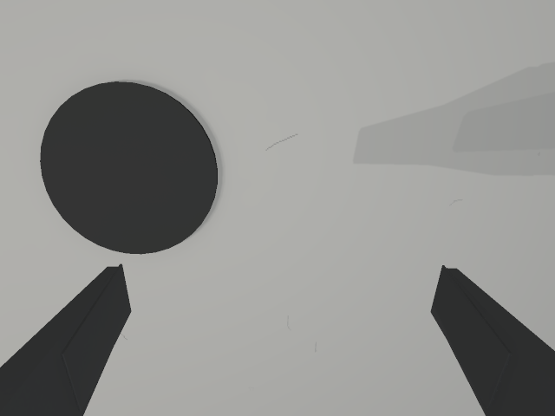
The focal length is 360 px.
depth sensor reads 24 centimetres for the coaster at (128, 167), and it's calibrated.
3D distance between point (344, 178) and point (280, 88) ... 7 centimetres
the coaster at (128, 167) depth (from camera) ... 24 centimetres
